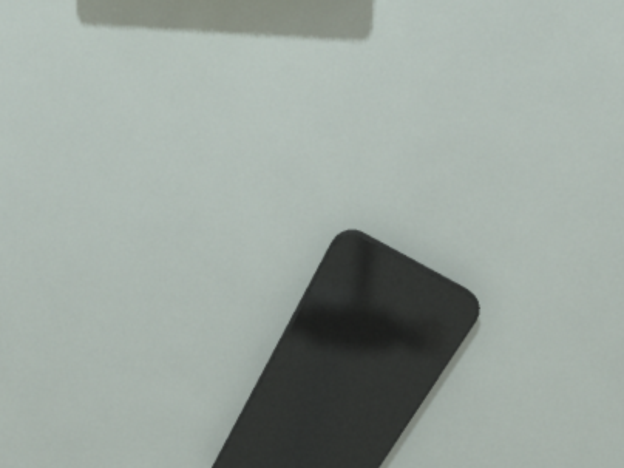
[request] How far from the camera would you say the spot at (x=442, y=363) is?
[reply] 18.2 cm
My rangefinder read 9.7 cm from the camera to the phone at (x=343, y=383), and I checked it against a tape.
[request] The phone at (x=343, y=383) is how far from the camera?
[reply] 9.7 cm
